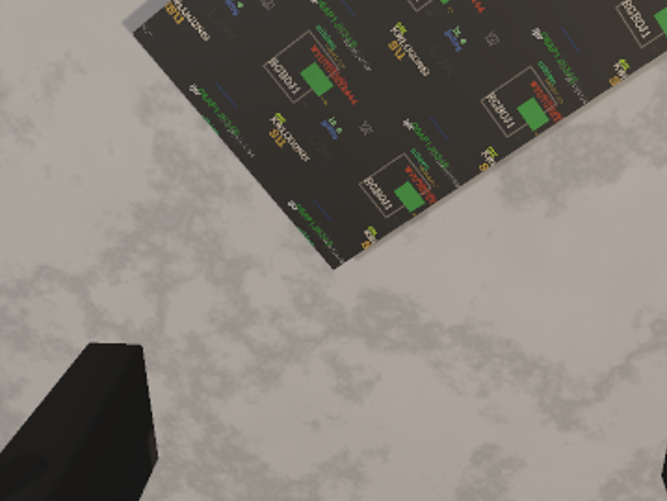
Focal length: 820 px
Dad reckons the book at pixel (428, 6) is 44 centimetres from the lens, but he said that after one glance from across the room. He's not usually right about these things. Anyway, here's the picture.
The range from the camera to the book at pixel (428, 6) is 33.6 centimetres.
